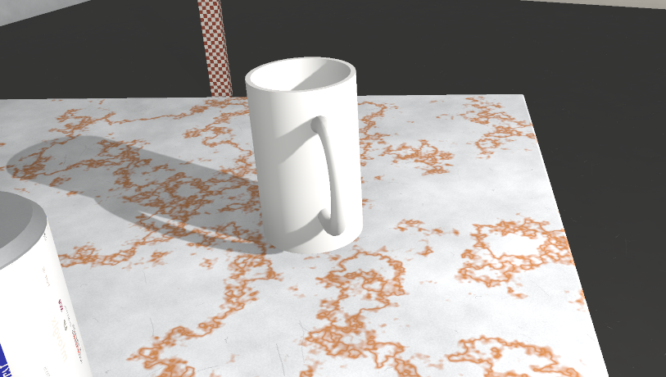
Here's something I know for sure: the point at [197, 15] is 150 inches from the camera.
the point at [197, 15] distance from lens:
150 inches
